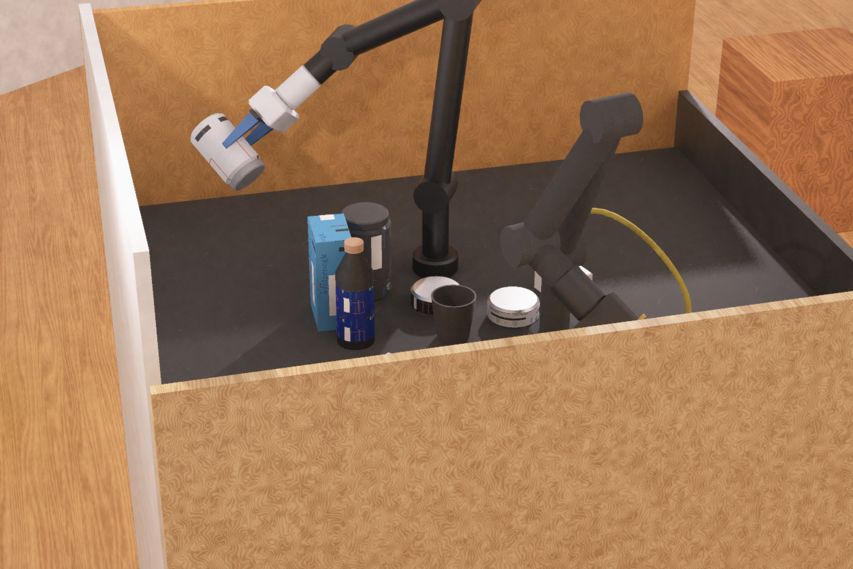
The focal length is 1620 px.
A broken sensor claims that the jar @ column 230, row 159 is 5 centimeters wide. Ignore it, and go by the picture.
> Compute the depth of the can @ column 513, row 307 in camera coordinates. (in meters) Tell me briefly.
2.62 metres, roughly.
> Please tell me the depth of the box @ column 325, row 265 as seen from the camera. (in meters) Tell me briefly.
The depth is 2.56 metres.
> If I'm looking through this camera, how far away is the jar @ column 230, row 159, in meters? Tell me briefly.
Somewhere near 2.76 metres.
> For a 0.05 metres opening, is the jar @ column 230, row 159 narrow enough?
no
